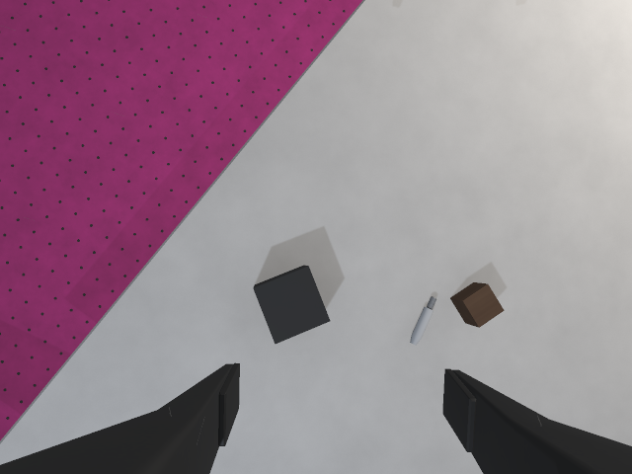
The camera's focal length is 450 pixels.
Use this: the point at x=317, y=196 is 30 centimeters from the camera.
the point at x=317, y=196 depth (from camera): 30 centimeters.
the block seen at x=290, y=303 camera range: 26 centimeters.
